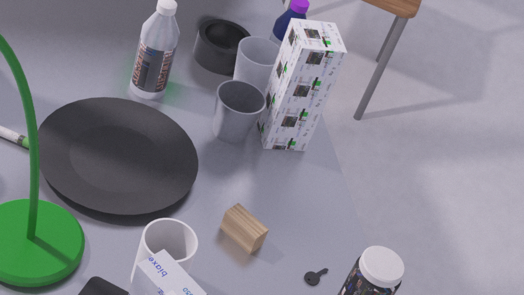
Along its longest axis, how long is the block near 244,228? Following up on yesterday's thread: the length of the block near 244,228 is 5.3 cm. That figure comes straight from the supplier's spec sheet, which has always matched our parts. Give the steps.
Actual size: about 5.3 cm (as stated)
Answer: 5.3 cm
